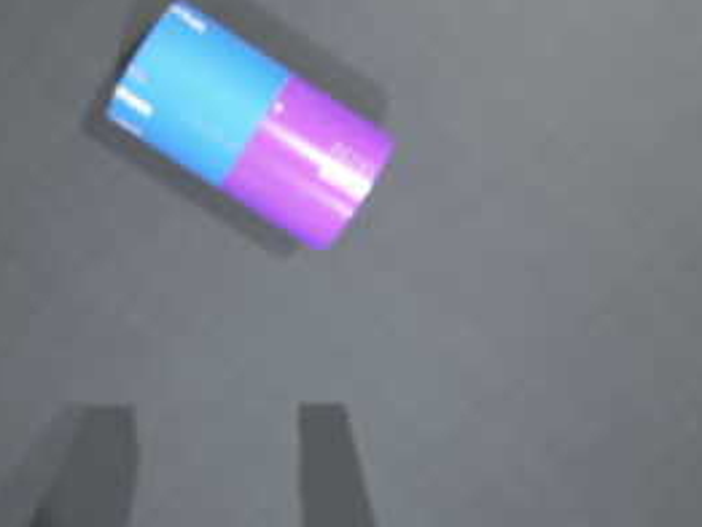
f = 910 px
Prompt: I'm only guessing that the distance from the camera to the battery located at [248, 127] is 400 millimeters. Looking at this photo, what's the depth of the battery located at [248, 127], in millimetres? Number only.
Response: 203

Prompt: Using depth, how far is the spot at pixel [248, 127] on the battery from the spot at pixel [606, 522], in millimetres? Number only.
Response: 153

